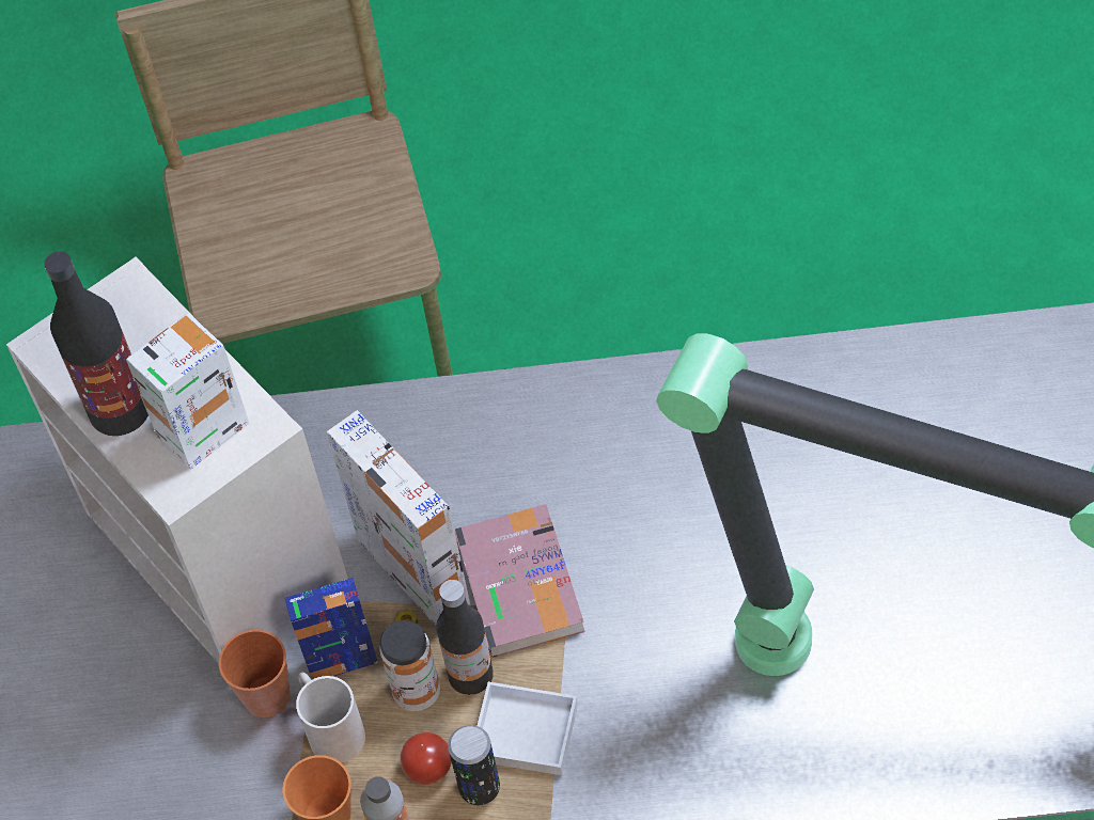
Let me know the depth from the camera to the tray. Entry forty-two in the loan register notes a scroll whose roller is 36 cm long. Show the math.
Real size ~ 12.0 cm
Edges: (479, 720), (570, 735)
Apparent size = sqrt((570 - 479)**2 + (735 - 720)**2) = 92 px
Focal length ~ 2310 px
Distance = focal length * real size / apparent size = 2310 * 12.0 / 92 = 301.3 cm
